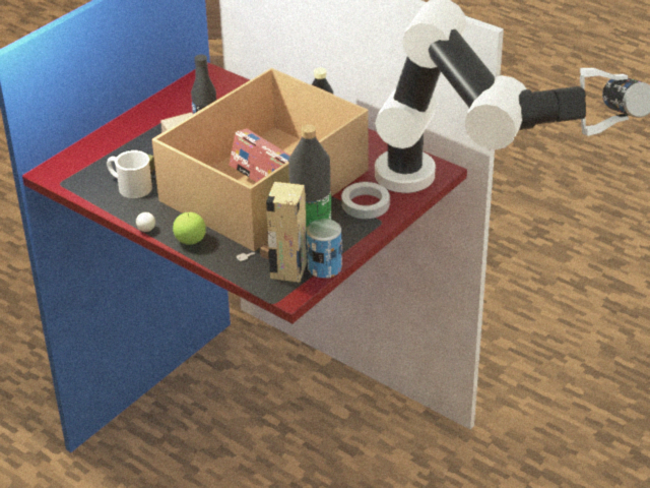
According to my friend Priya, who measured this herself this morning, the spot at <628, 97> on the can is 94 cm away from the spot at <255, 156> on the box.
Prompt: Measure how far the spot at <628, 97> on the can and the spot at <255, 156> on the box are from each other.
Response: 94 cm

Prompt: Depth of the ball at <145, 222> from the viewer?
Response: 337 cm

